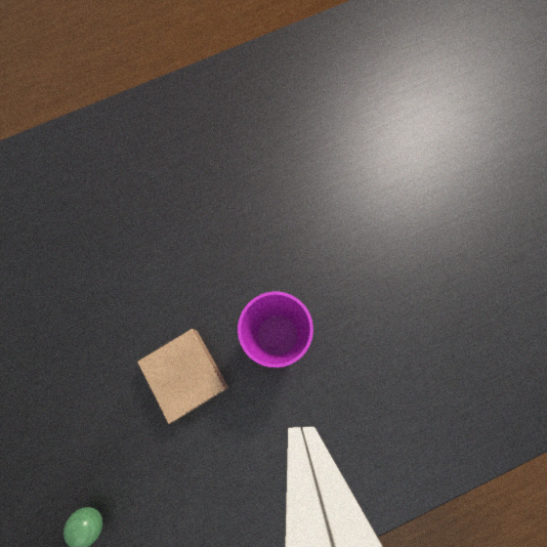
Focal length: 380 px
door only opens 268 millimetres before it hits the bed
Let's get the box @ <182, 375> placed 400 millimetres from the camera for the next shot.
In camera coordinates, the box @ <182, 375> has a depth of 413 millimetres.
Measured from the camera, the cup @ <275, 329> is 444 millimetres away.
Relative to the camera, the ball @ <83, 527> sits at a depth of 375 millimetres.
